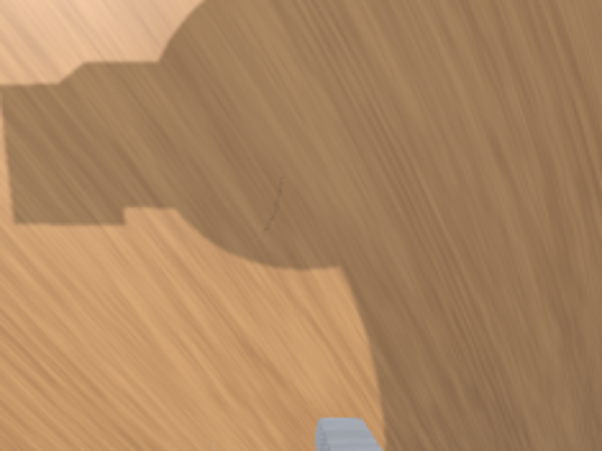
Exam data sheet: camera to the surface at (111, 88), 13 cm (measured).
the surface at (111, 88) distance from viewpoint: 13 cm
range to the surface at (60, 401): 17.1 cm
